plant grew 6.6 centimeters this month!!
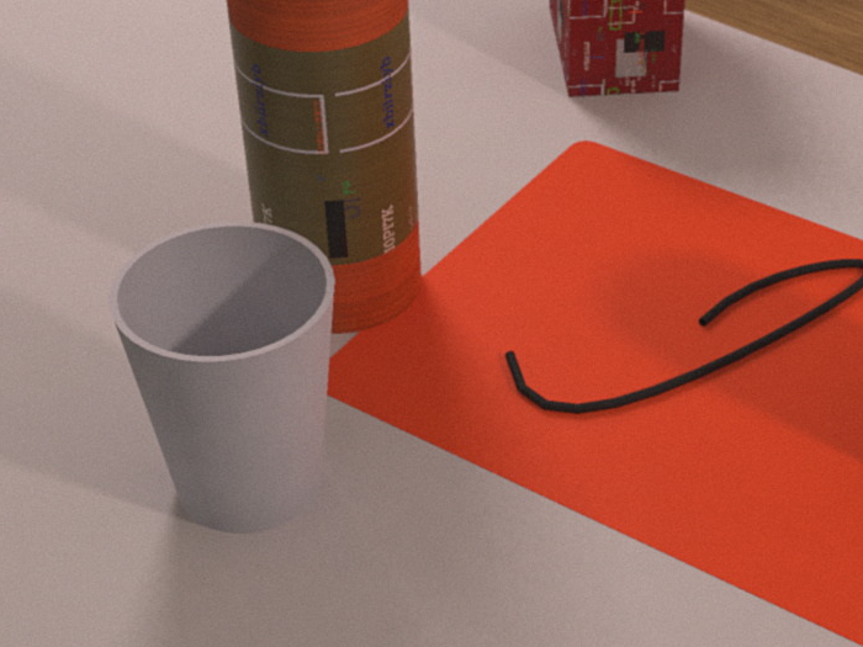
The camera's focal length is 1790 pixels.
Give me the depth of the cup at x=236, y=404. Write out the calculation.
True size ≈ 12.4 cm
Edges: (197, 226), (302, 512)
Size in the image = √((302 - 197)² + (512 - 226)²) = 305 px
Depth = focal length · true size / size in the image = 1790 · 12.4 / 305 = 72.8 cm
